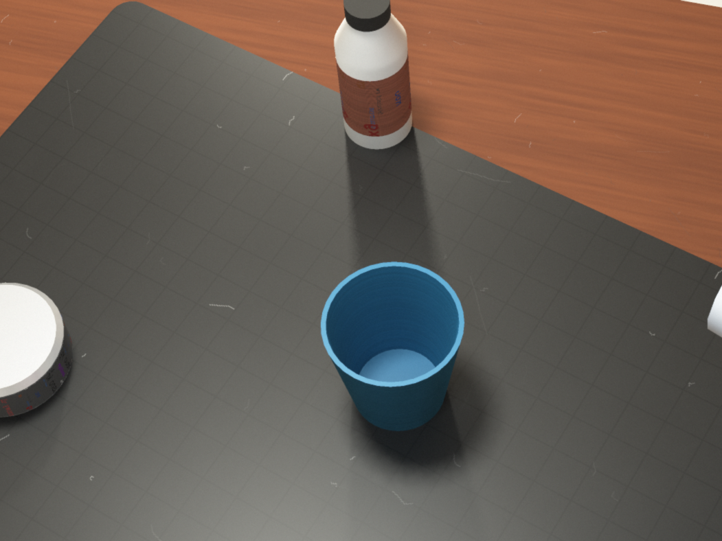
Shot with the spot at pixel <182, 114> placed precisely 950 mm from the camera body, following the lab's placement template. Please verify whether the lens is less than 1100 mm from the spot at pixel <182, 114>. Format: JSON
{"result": true}

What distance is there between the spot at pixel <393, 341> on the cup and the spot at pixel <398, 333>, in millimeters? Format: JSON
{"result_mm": 7}

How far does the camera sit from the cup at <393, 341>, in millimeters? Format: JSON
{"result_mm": 846}

